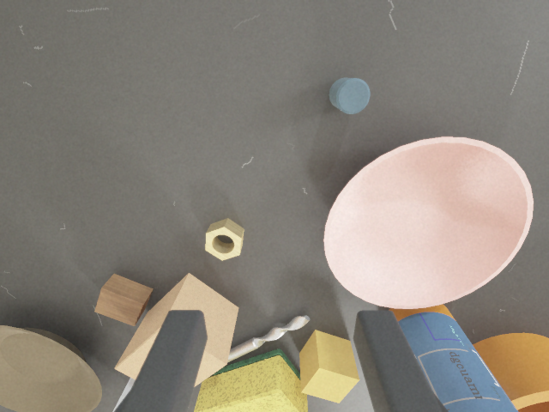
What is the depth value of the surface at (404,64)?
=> 15.4 cm
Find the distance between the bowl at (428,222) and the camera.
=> 19.3 cm
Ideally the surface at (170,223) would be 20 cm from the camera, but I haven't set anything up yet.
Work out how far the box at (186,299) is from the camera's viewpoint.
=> 20.6 cm
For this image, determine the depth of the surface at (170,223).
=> 20.7 cm
